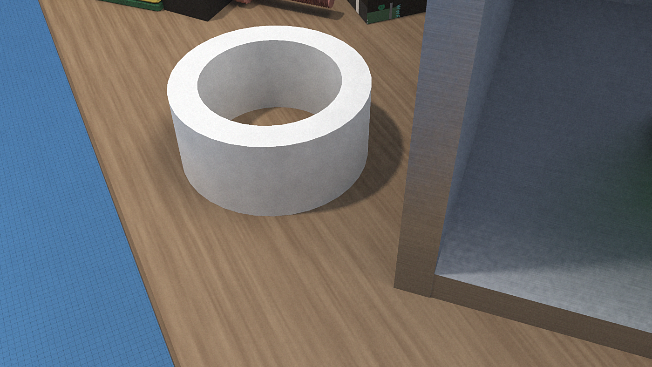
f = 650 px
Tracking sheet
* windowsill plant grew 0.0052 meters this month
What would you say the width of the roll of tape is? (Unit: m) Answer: The roll of tape measures 0.1 meters across.
